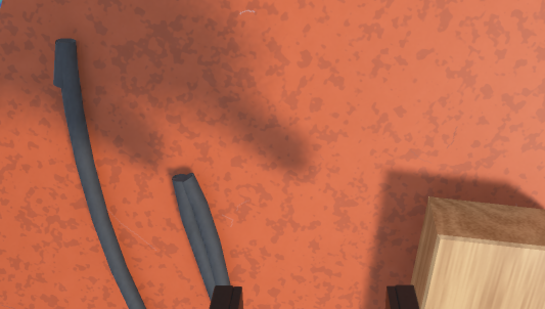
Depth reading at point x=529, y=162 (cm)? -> 19.5 centimetres
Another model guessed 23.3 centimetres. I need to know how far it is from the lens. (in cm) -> 19.5 centimetres
